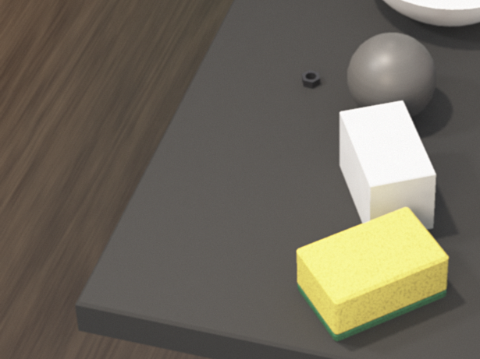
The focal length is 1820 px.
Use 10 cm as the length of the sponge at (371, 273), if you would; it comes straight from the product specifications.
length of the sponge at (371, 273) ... 10 cm
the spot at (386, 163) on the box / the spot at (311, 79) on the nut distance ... 18 cm
